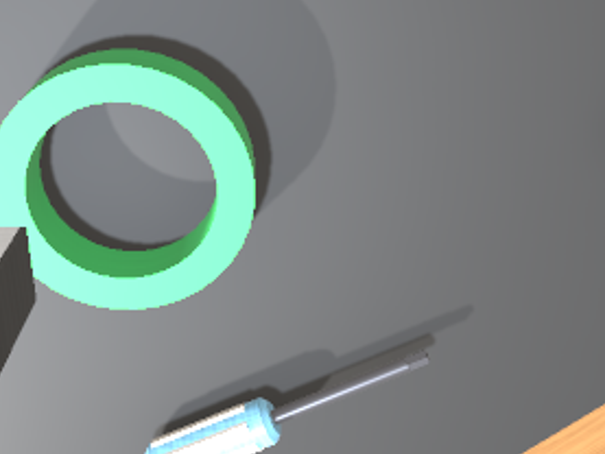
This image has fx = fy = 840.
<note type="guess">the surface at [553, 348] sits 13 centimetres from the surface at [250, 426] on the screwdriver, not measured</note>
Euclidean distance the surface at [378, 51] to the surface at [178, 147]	9.2 centimetres
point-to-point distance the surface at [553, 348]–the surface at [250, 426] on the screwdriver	14.5 centimetres
